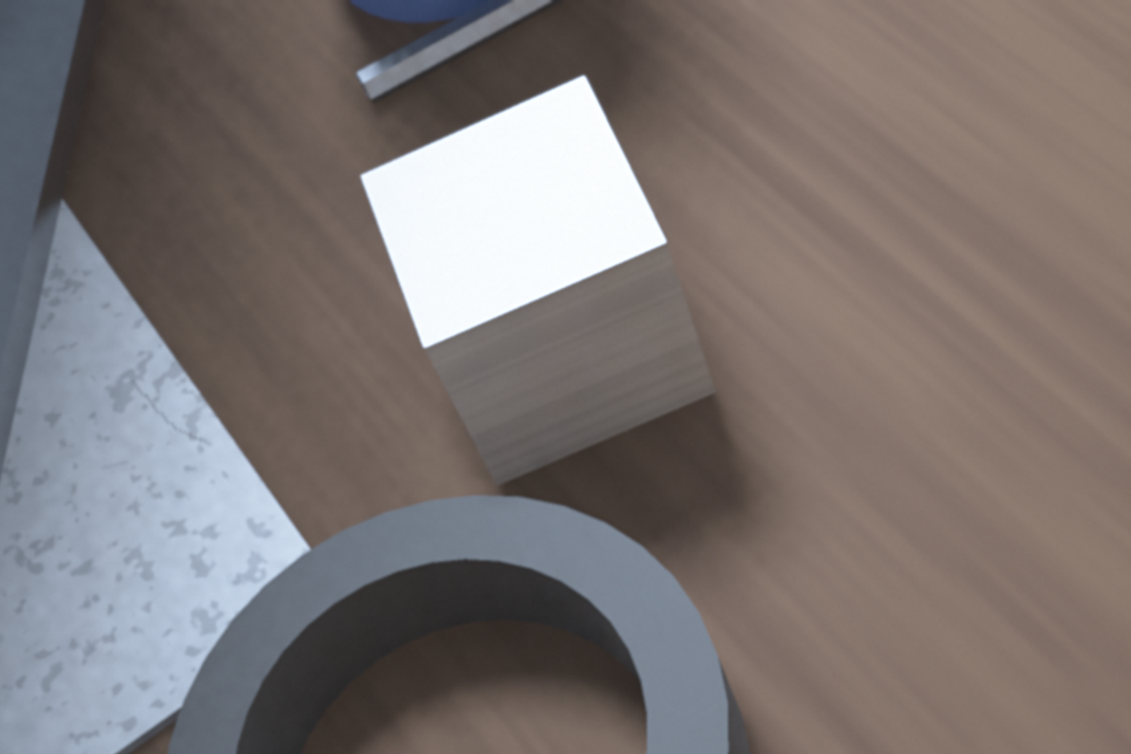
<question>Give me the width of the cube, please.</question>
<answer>Approximately 4.8cm</answer>
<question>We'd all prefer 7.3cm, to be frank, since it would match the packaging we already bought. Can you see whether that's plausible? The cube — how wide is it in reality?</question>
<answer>Approximately 4.8cm</answer>
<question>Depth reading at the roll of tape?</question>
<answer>Approximately 36.6cm</answer>
